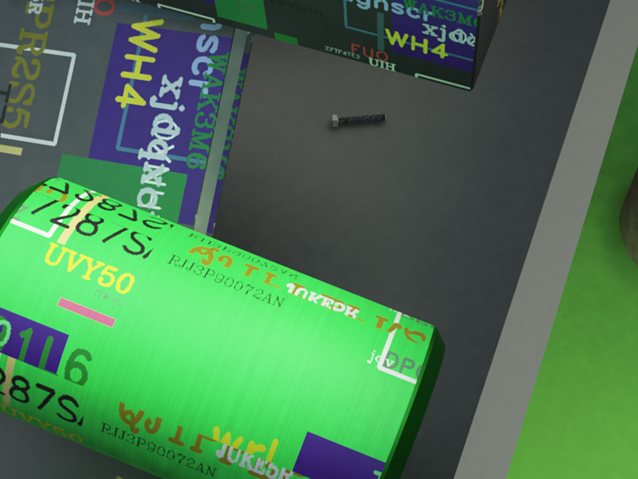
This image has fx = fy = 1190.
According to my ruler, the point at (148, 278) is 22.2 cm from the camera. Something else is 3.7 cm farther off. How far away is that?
25.9 cm.

